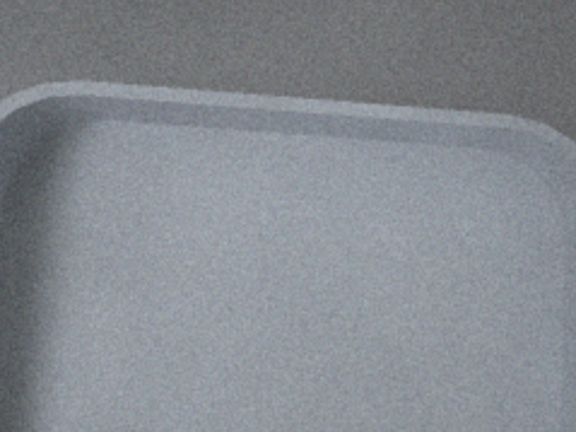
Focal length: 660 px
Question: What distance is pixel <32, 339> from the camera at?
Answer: 11.2 cm

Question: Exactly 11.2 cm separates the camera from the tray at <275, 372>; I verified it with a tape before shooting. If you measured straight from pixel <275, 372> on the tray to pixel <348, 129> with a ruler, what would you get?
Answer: 4.3 cm

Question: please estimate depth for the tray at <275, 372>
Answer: 11.2 cm

